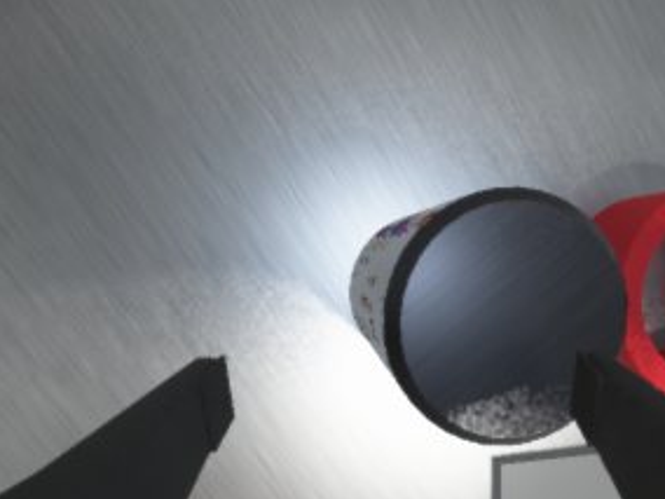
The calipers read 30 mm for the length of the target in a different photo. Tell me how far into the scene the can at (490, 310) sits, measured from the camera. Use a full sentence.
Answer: In camera coordinates, the can at (490, 310) has a depth of 125 mm.
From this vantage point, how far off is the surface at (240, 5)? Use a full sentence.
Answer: The distance between the lens and the surface at (240, 5) is 233 mm.
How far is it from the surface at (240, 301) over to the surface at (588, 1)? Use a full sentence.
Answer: The segment joining the surface at (240, 301) and the surface at (588, 1) has a length of 227 mm.
